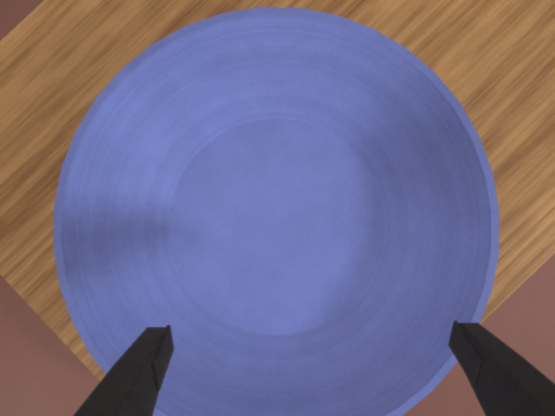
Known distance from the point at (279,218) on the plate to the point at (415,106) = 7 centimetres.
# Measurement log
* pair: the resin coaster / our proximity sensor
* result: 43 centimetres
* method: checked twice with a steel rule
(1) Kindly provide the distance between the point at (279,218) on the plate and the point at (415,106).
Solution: 7 centimetres.
